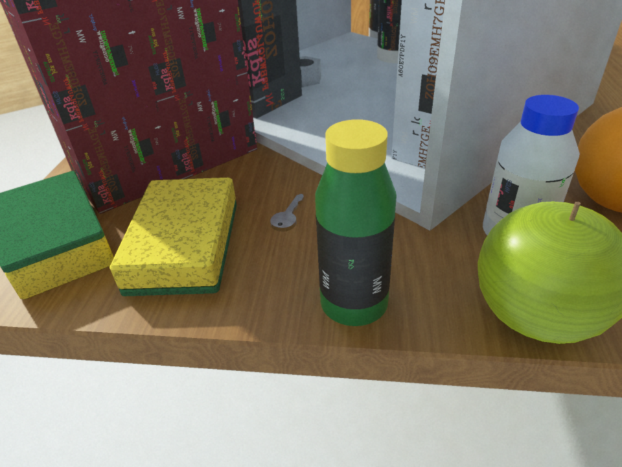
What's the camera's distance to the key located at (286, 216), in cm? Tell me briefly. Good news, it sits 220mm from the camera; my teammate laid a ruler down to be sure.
That's 22 cm.
